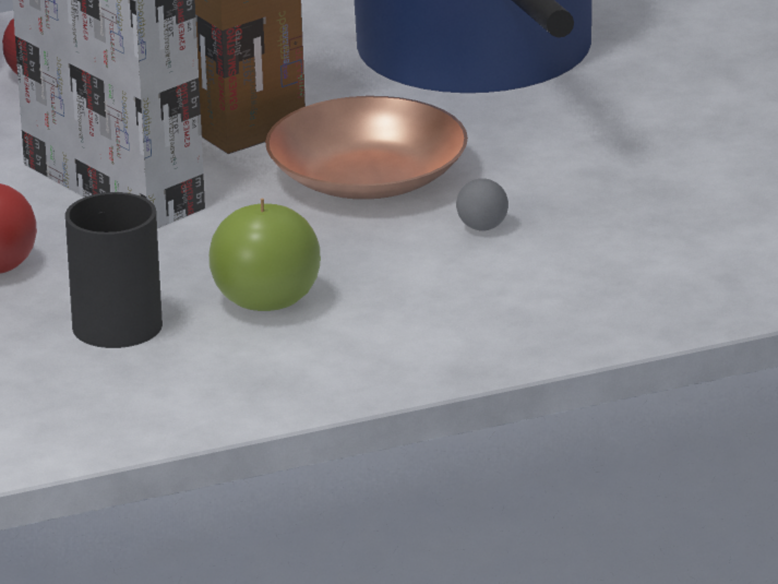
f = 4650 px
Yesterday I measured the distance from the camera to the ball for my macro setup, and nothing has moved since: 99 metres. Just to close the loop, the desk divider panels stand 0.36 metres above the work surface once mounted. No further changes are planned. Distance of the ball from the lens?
99 metres can't be right. It looks like about 3.52 metres.
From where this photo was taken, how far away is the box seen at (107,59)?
3.54 metres
